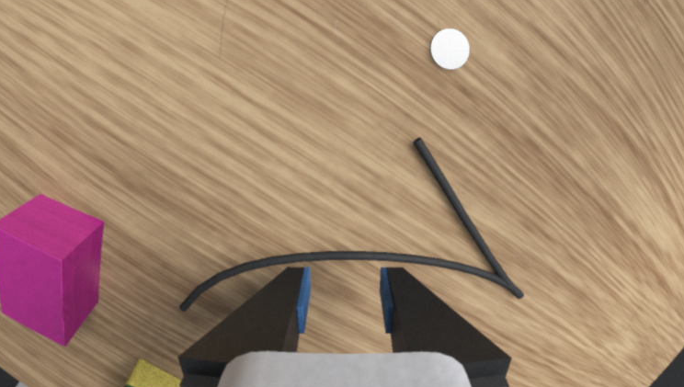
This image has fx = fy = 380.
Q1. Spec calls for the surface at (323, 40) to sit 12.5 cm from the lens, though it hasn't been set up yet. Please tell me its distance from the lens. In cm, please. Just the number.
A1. 15.9

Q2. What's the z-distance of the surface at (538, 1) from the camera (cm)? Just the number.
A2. 15.7

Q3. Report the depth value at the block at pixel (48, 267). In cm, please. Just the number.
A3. 13.8

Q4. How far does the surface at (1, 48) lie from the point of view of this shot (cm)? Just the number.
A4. 14.1

